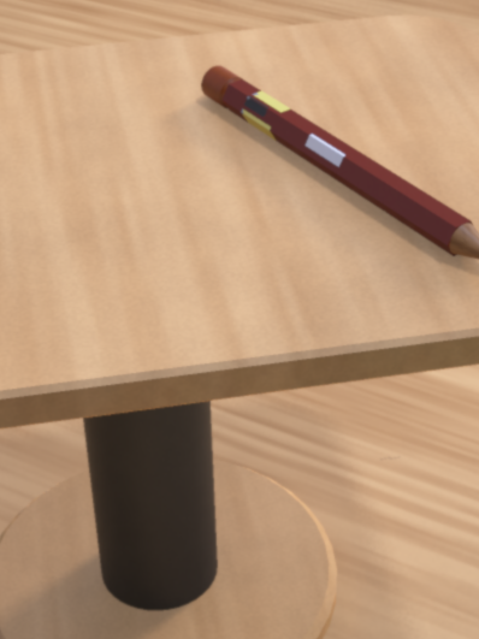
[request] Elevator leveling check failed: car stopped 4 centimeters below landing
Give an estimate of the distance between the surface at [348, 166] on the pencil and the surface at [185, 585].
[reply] 11.4 centimeters
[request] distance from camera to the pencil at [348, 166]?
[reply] 27.2 centimeters
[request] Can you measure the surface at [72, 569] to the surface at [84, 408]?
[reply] 12.3 centimeters
